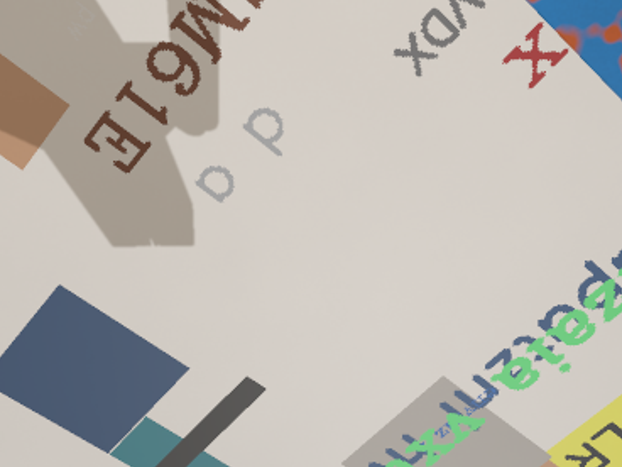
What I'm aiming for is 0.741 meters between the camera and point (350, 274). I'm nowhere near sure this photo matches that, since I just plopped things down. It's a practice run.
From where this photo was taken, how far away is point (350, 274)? 0.162 meters
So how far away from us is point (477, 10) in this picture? 0.14 meters
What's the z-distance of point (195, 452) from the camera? 0.18 meters
